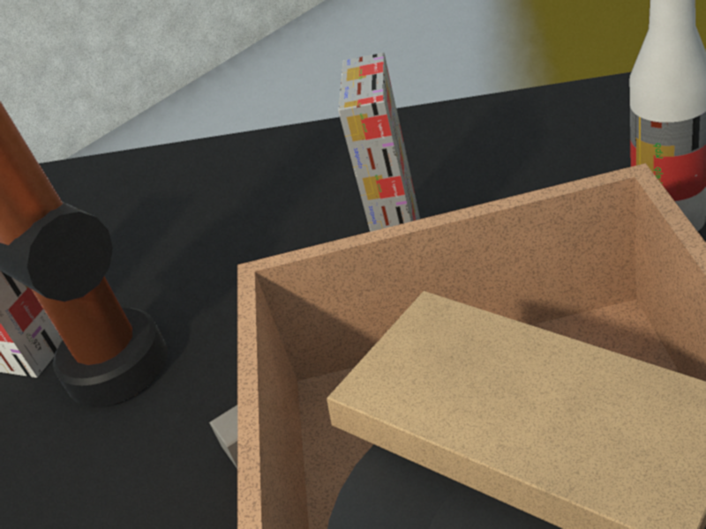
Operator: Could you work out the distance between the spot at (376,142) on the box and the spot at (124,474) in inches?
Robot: 12.6 inches
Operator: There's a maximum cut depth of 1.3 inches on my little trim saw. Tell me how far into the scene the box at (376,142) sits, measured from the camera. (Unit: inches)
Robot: 25.4 inches
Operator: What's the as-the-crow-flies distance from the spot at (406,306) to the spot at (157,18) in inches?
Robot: 104.9 inches
